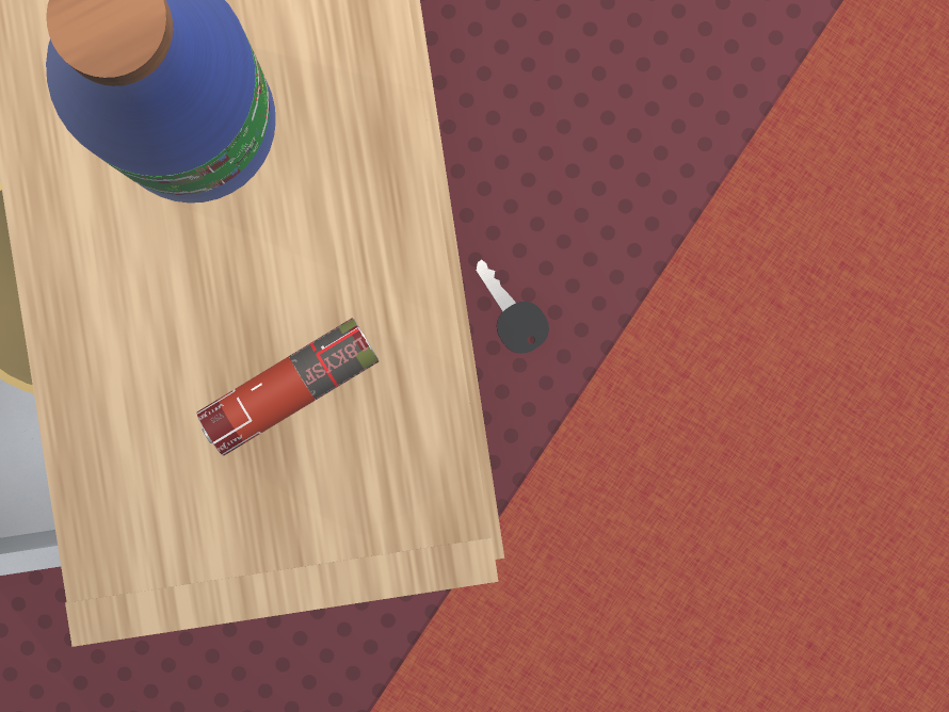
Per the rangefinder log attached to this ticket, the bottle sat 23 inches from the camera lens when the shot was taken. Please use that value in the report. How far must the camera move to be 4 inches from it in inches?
19 inches
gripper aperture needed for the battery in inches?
about 0.7 inches
